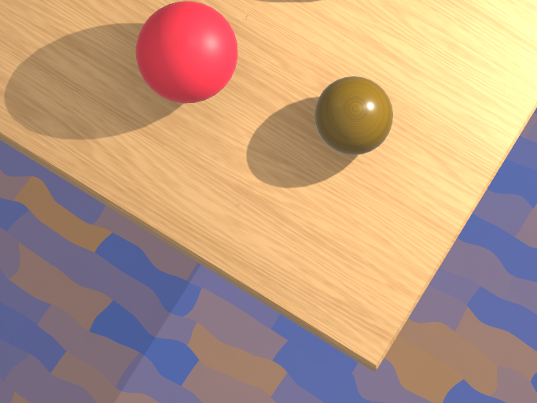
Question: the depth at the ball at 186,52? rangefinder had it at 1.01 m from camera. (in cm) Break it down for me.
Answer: Distance = 101.0 cm (as stated)
So the depth is 101.0 cm.
